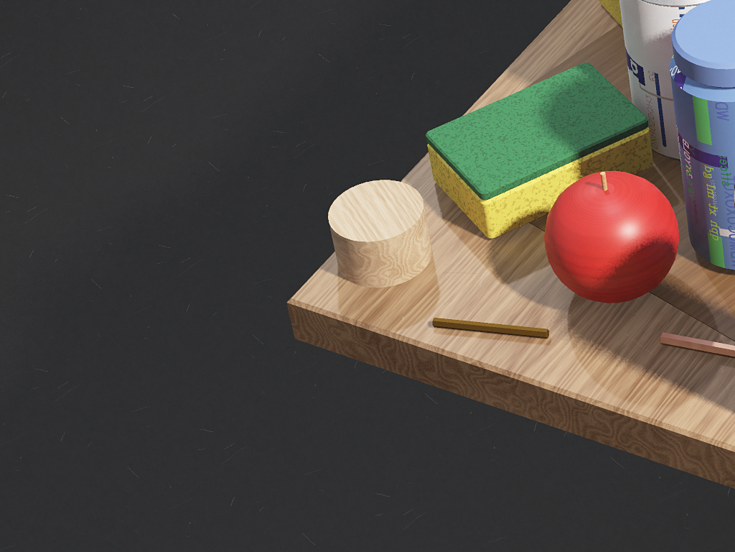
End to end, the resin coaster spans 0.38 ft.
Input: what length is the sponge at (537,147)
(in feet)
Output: 0.4 ft
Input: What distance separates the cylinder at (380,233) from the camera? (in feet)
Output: 5.3 ft
